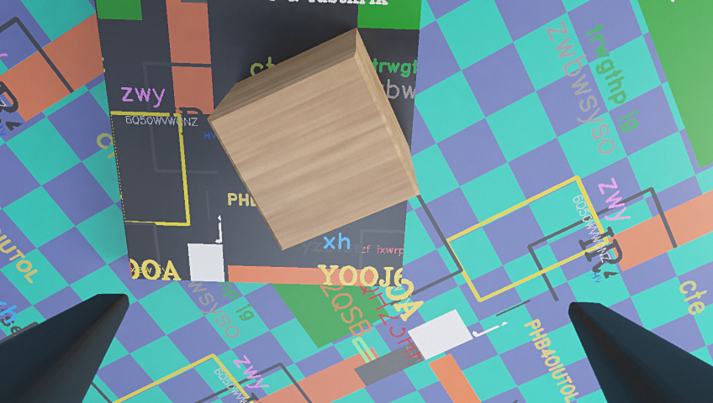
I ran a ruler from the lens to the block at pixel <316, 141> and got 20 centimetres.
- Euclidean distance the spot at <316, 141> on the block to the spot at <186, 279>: 12 centimetres
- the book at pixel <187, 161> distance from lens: 26 centimetres
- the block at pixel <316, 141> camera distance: 20 centimetres
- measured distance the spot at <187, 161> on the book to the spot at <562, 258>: 18 centimetres
